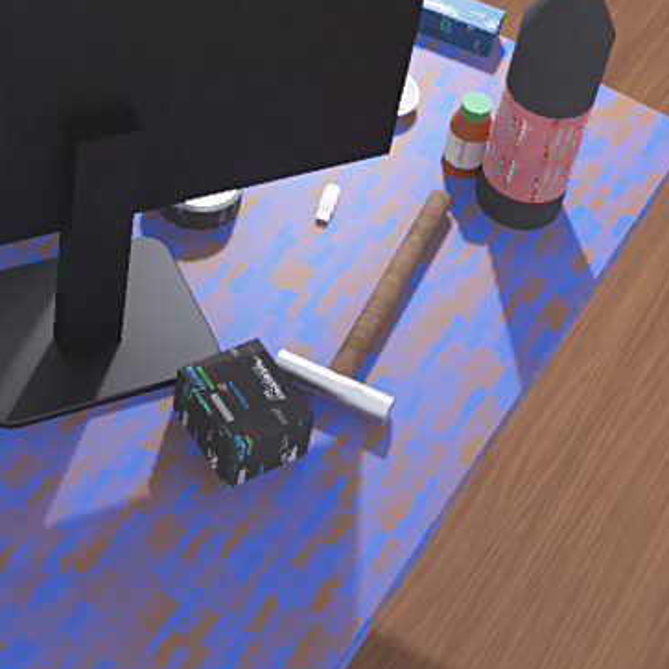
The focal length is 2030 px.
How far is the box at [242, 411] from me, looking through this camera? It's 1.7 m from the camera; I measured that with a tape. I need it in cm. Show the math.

Distance from the camera = 170.0 cm (as stated)
So the depth is 170.0 cm.
